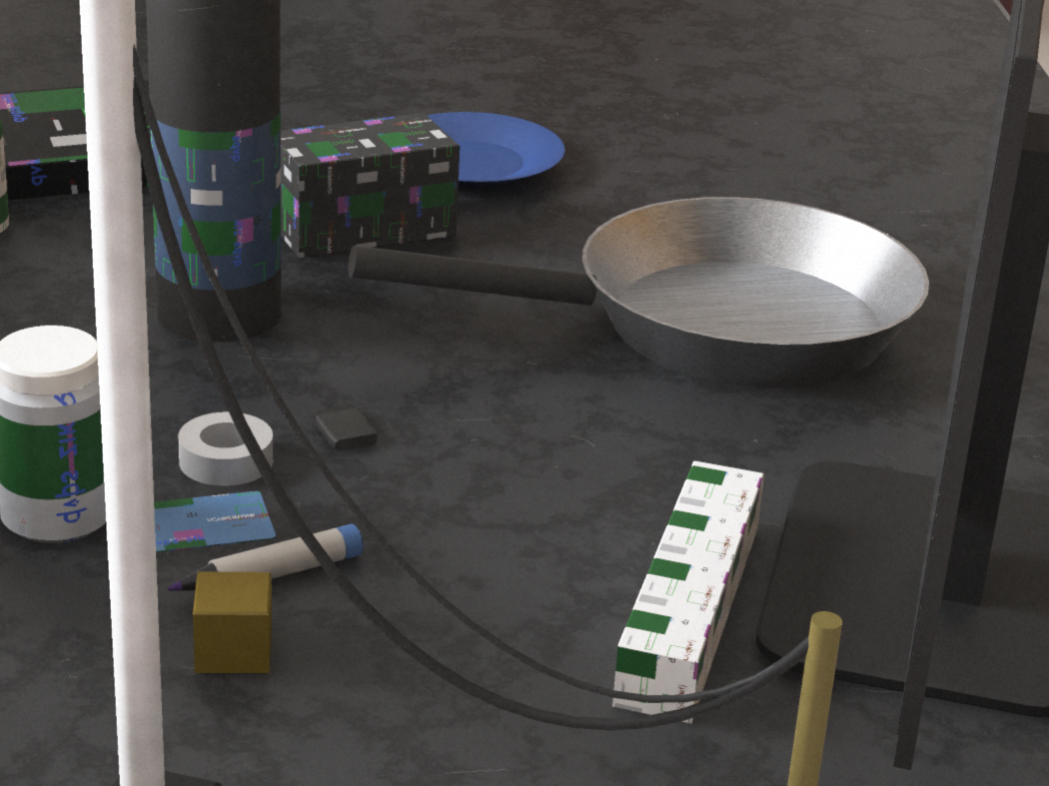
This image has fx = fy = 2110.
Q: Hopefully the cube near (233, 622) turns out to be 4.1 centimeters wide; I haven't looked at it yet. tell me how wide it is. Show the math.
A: Distance ≈ 110.6 cm
Endpoints: (193, 622), (271, 622)
Apparent span = 271 - 193 = 78 px
True span = distance * apparent span / focal length = 110.6 * 78 / 2110 = 4.1 cm
